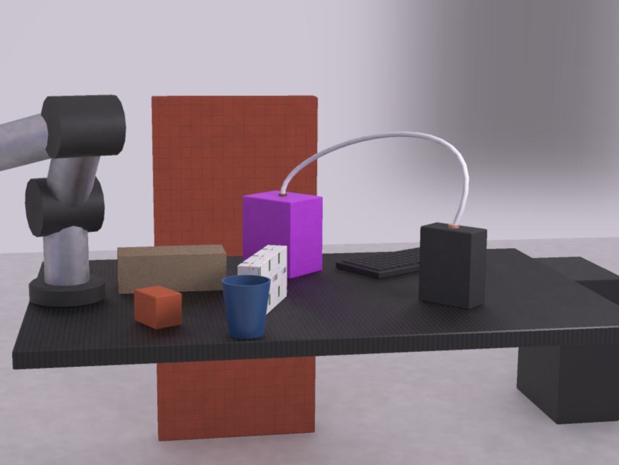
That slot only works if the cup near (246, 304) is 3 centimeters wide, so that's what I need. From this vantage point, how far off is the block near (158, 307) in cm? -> 176 centimeters.
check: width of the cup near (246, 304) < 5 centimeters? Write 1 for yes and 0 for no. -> 0
